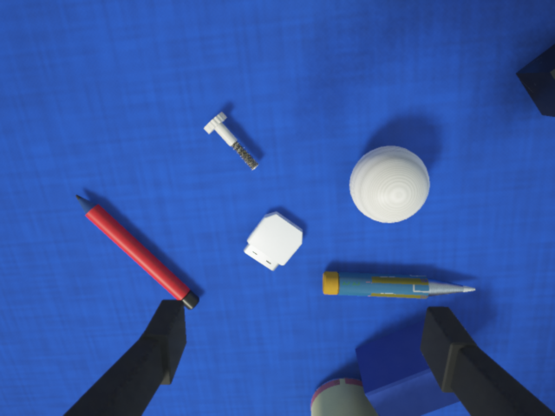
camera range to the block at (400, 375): 22.8 cm.
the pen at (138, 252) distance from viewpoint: 24.3 cm.
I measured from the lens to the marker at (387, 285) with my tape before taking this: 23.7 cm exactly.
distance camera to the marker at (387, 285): 23.7 cm.
